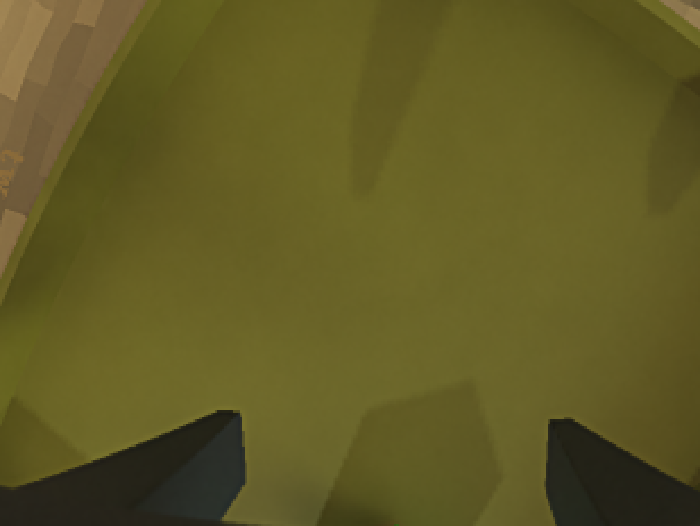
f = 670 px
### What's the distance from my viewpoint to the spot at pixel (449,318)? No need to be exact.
Approximately 0.16 meters.

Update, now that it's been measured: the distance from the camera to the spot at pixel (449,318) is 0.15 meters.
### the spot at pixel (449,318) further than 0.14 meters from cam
Yes.

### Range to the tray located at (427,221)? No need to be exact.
The depth is 0.15 meters.

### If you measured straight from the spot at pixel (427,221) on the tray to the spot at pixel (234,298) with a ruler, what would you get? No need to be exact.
0.05 meters

